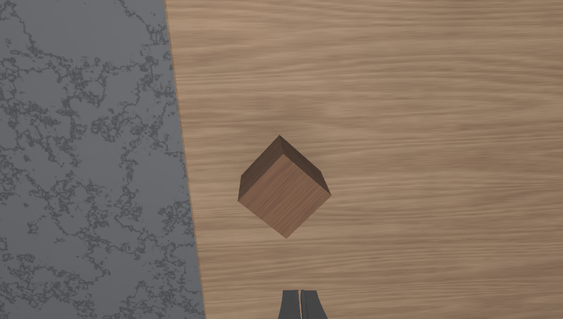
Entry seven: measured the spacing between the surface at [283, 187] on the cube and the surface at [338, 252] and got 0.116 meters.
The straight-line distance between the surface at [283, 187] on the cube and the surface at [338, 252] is 0.116 meters.
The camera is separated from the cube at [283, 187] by 0.243 meters.
